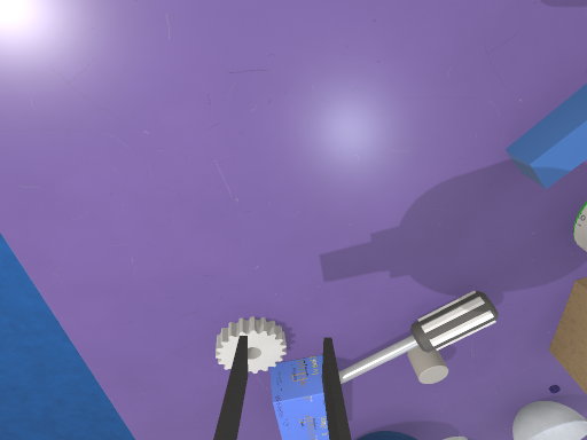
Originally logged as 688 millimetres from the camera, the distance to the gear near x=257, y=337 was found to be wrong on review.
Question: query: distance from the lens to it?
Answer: 263 millimetres

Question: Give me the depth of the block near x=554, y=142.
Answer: 193 millimetres

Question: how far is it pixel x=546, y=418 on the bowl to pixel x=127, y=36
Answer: 534 millimetres

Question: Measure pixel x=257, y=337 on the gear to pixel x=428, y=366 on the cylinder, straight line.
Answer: 155 millimetres

